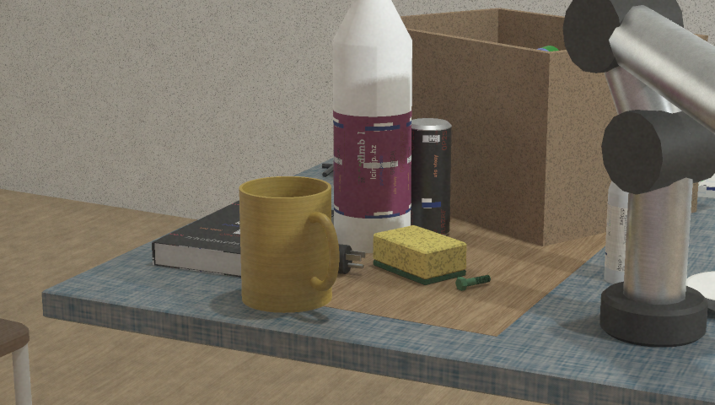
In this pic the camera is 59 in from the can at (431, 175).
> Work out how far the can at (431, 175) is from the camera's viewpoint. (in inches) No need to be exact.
59 in
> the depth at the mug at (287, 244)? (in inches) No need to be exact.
about 50 in
